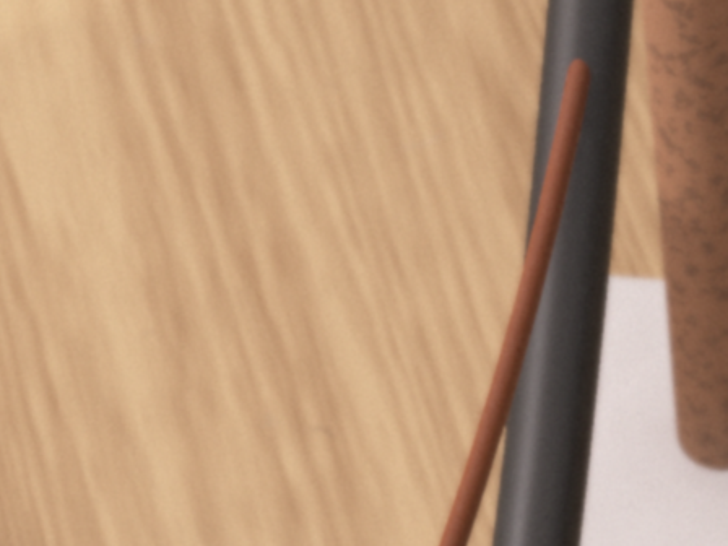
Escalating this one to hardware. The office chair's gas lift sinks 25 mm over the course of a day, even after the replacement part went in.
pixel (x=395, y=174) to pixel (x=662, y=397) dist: 104 mm
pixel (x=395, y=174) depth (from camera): 949 mm
